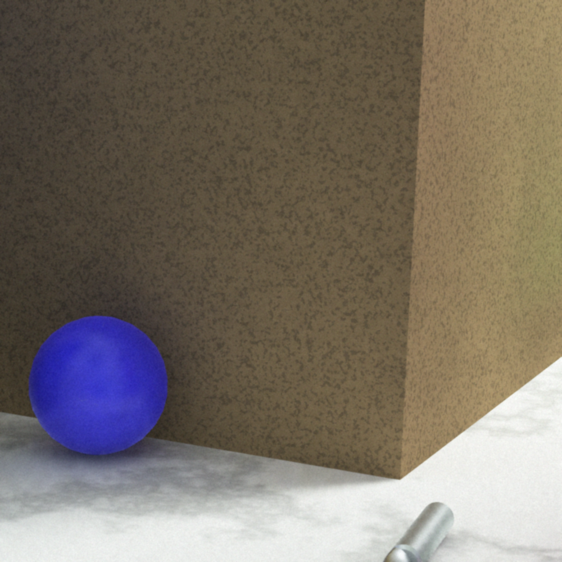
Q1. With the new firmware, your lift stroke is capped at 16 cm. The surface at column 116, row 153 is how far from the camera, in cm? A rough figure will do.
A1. 49 cm.

